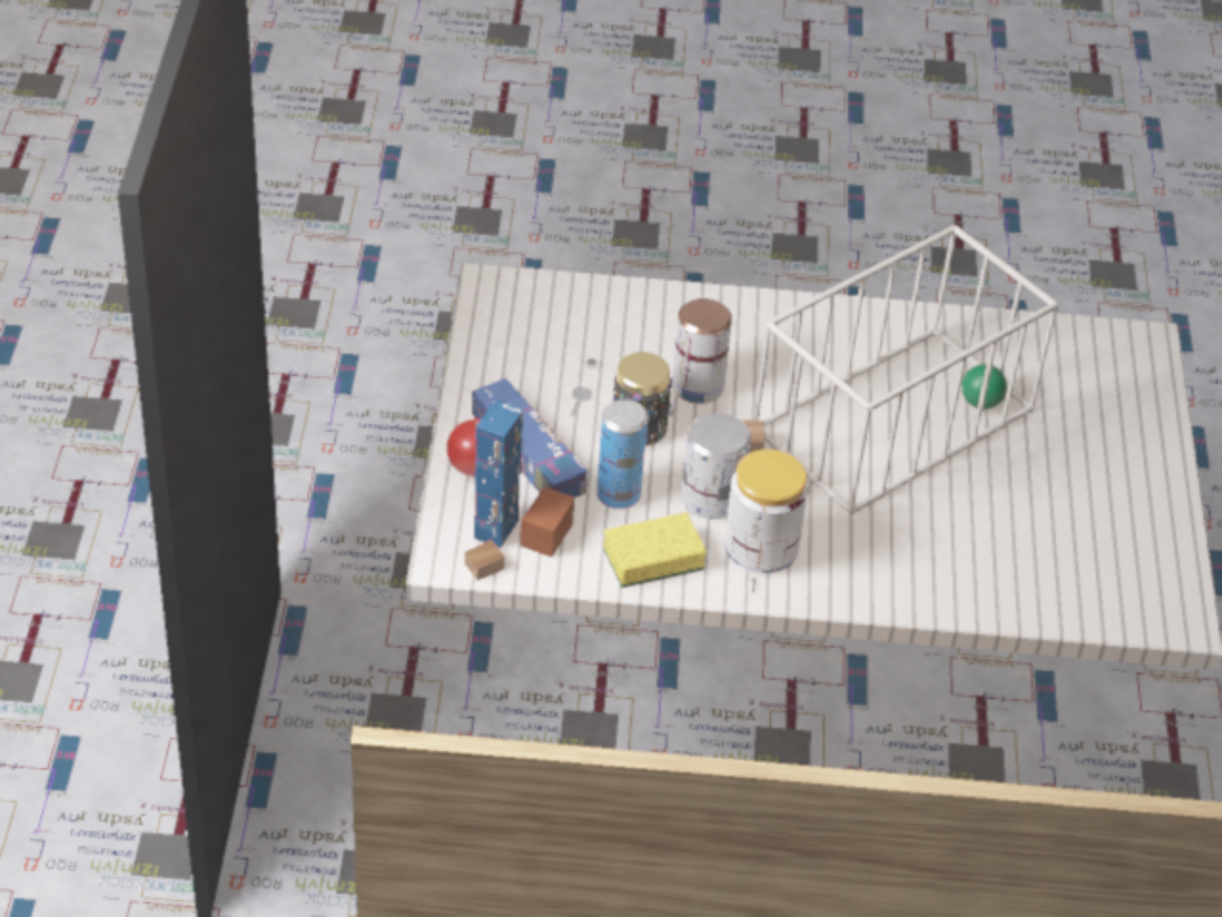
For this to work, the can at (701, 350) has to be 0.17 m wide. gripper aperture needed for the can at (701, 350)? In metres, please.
Maybe 0.06 m.

